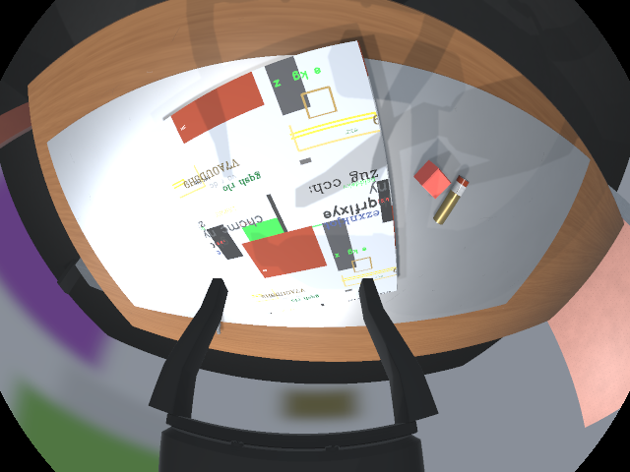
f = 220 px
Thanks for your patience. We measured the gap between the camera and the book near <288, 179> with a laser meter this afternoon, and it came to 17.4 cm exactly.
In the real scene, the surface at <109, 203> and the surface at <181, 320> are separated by 28 cm, point to point.
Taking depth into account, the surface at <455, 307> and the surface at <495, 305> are 15 cm apart.
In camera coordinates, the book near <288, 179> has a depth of 17.4 cm.
